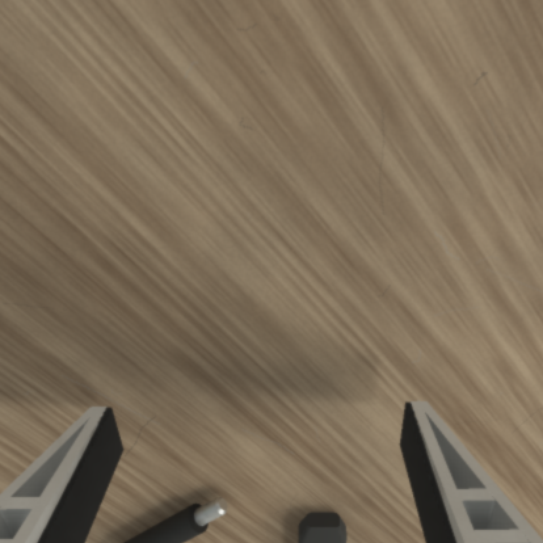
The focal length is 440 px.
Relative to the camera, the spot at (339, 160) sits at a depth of 96 mm.
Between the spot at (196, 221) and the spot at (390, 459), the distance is 95 mm.
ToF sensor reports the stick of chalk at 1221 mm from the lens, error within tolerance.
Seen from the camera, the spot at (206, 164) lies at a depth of 98 mm.
